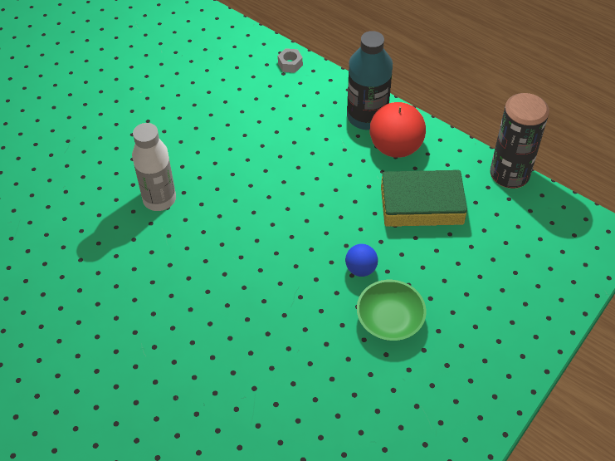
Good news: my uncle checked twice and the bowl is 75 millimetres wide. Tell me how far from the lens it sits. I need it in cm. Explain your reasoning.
Actual span = 7.5 cm (from the question)
Edges: (357, 310), (425, 310)
Span in the image = 425 - 357 = 68 px
Focal length ≈ 920 px
Distance = focal length · actual span / span in the image = 920 · 7.5 / 68 = 101.5 cm
